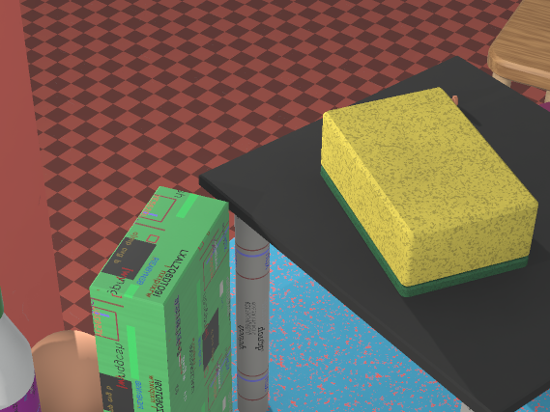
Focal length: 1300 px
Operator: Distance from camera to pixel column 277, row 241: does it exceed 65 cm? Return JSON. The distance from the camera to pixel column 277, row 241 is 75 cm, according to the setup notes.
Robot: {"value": true}
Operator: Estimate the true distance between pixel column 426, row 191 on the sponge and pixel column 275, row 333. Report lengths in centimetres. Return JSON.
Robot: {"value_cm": 29.8}
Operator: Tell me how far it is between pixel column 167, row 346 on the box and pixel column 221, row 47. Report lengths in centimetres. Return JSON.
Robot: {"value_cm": 257.4}
